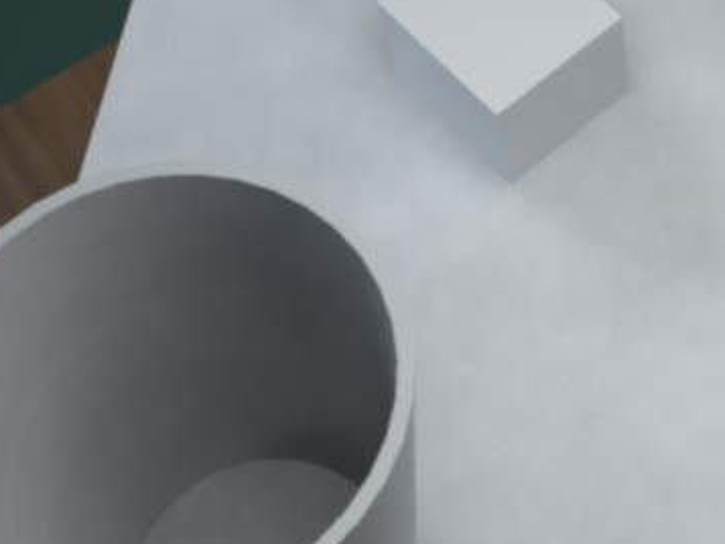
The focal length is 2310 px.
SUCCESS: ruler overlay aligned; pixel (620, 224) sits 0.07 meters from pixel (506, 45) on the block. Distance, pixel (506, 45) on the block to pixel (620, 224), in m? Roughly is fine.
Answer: 0.07 meters
